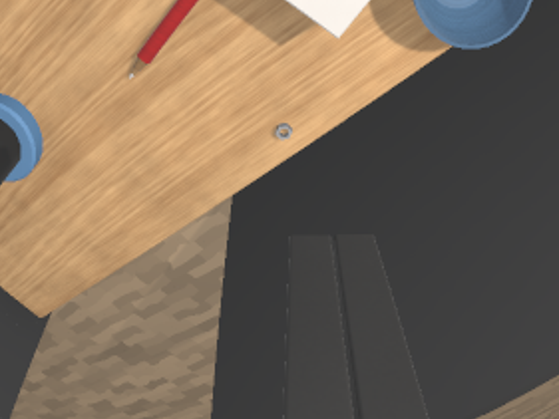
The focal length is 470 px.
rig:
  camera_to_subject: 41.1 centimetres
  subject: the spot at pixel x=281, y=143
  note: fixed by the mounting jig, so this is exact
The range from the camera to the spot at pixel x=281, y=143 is 41.1 centimetres.
